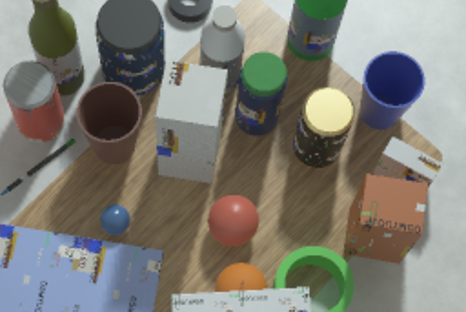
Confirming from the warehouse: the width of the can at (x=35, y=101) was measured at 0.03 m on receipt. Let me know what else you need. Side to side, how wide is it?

0.03 m

